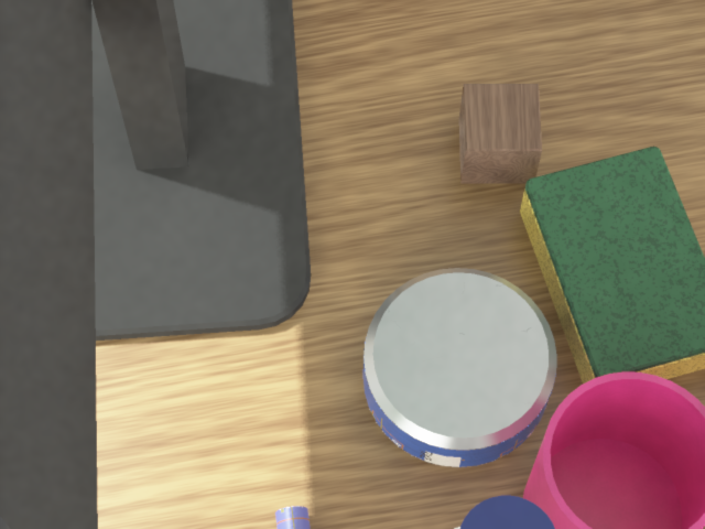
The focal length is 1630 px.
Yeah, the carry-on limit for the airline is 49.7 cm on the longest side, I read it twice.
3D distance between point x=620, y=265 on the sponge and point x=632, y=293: 1.5 cm
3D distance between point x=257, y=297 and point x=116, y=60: 13.3 cm
